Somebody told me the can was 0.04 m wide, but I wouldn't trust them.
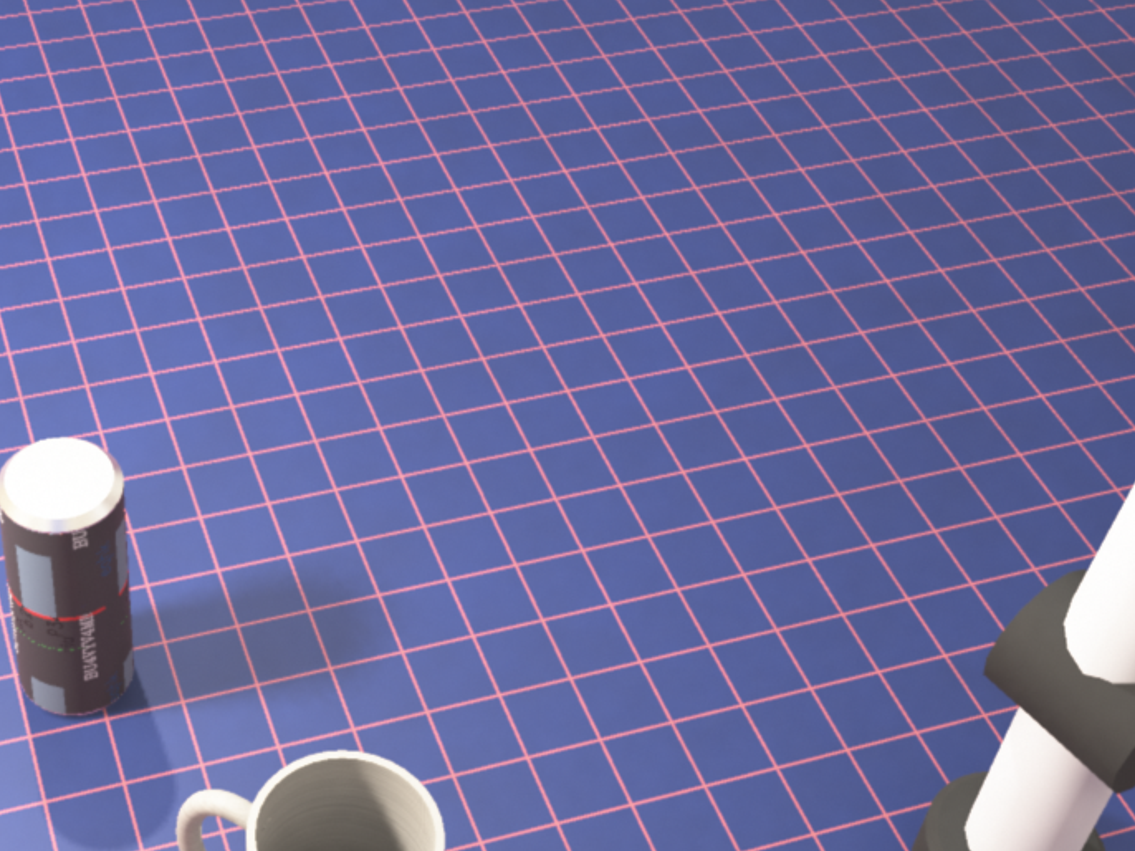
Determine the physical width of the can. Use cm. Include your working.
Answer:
Depth ≈ 82.6 cm
Opposite edges: (6, 580), (127, 573)
Apparent size = √((127 − 6)² + (580 − 573)²) = 121 px
Focal length ≈ 1940 px
Real size = depth × apparent size / focal length = 82.6 × 121 / 1940 = 5.2 cm
